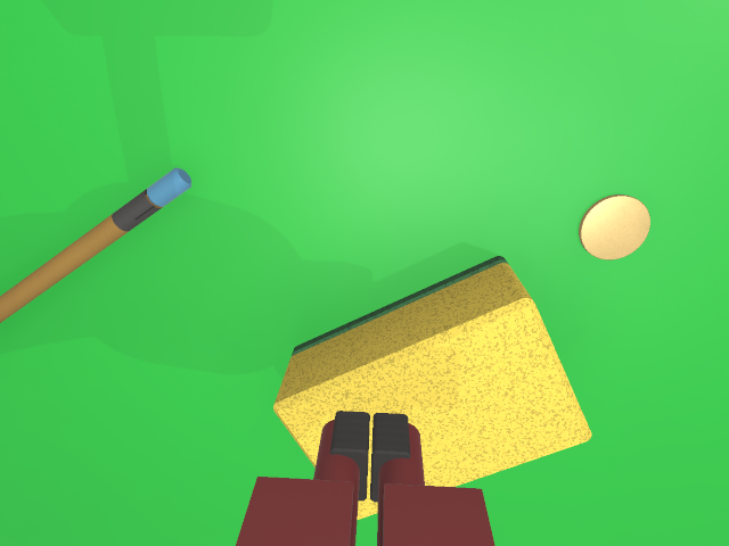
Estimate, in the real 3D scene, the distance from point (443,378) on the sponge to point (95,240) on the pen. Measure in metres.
0.129 m

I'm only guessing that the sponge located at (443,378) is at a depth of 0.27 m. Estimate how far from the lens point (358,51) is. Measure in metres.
0.143 m

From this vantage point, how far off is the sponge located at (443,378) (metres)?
0.142 m

